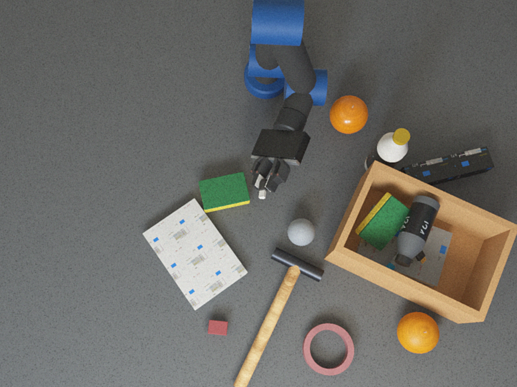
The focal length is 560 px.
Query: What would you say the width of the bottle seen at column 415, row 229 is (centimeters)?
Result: 4.9
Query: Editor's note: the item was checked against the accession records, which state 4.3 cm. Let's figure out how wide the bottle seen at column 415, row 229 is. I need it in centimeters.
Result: 4.3
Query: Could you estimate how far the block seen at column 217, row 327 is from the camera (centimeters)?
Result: 98.4
